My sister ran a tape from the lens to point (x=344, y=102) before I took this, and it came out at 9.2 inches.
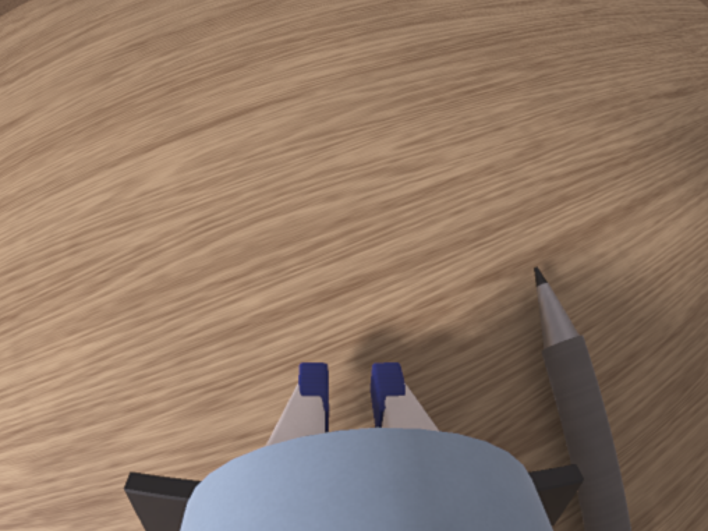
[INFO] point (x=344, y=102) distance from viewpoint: 9.2 inches.
